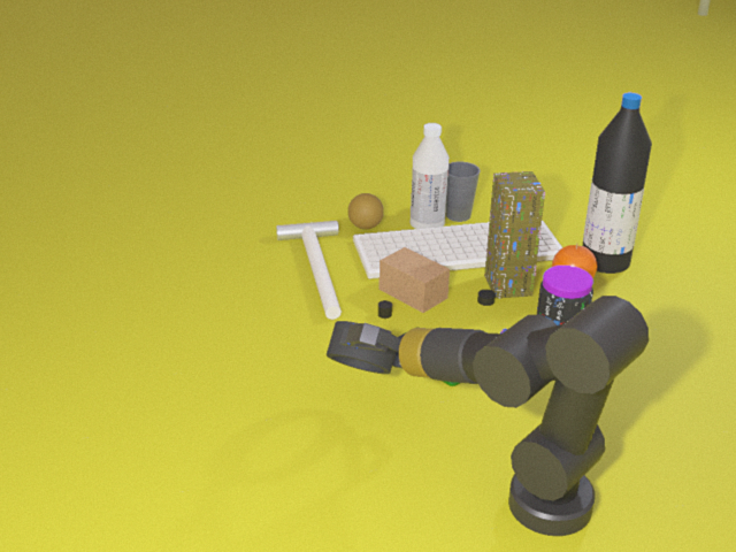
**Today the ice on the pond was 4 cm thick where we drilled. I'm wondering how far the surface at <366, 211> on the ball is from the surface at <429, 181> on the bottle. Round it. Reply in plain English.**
Looks like 13 cm.

